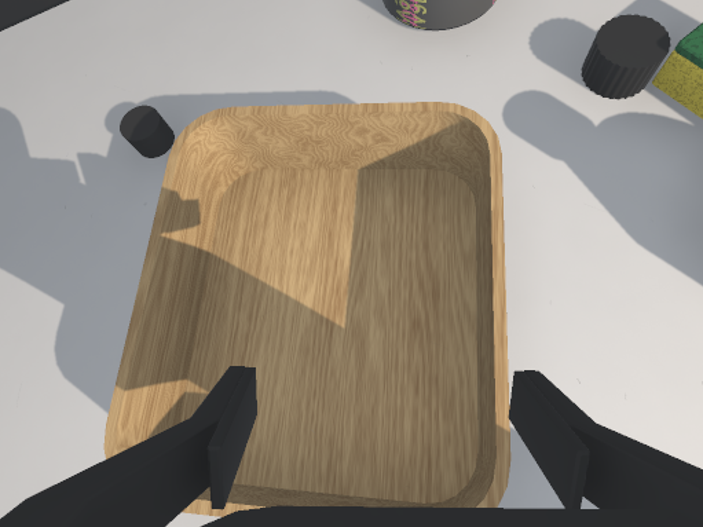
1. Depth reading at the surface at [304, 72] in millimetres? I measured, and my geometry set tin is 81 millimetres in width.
325 millimetres
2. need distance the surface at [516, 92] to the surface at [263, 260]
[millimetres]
194 millimetres
